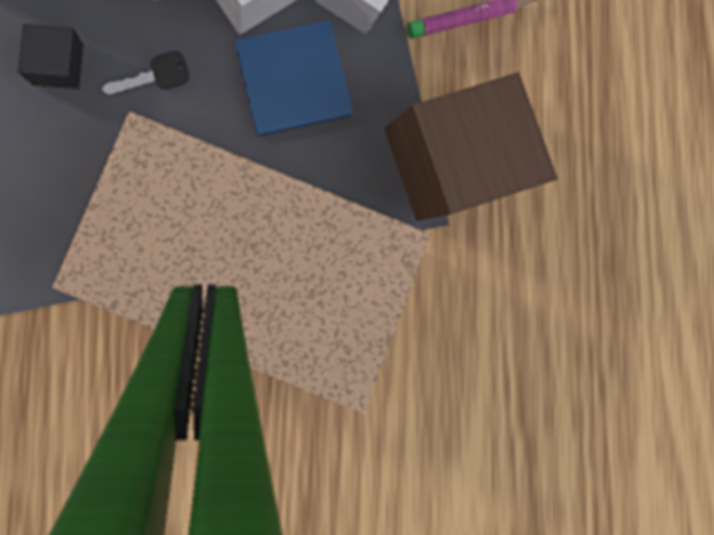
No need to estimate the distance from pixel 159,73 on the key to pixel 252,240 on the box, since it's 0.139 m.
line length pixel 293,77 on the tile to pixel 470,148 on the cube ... 0.123 m
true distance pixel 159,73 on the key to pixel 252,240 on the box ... 0.139 m
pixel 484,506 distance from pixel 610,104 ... 0.275 m
